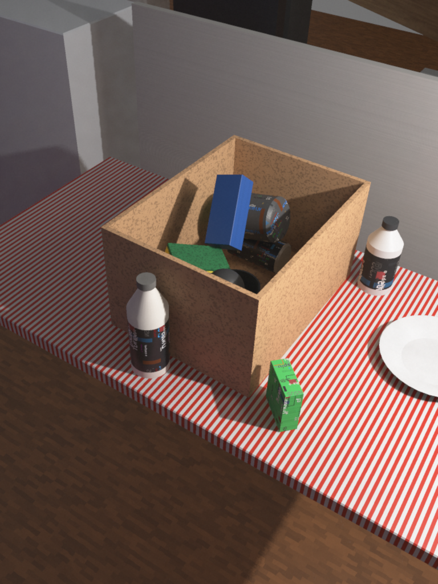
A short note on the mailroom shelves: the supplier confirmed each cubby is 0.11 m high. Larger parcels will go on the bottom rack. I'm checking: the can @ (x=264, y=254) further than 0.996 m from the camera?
yes
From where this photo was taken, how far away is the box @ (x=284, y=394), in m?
about 0.937 m
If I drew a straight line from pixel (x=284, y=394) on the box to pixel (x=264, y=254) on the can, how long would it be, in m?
about 0.388 m
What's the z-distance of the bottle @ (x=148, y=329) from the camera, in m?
about 0.988 m
